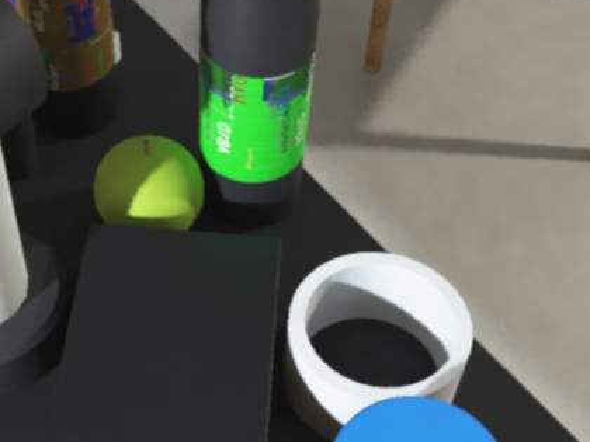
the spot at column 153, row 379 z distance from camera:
50.6 cm
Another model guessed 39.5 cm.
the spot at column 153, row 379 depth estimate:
50.6 cm
